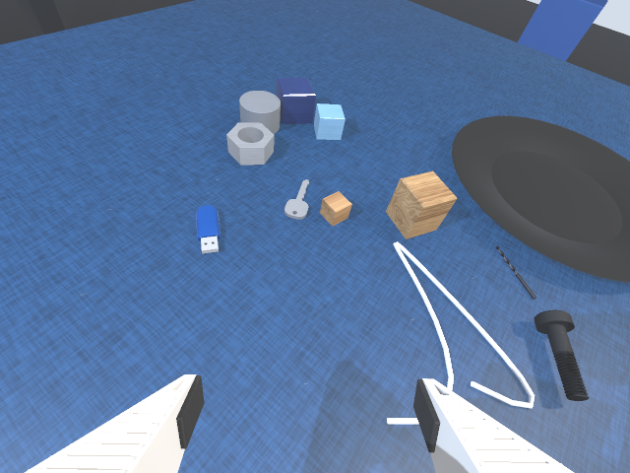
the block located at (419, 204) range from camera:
25.3 cm
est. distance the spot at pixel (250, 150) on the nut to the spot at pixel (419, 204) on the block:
15.8 cm
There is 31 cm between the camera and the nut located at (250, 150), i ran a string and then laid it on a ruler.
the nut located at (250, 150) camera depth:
31 cm
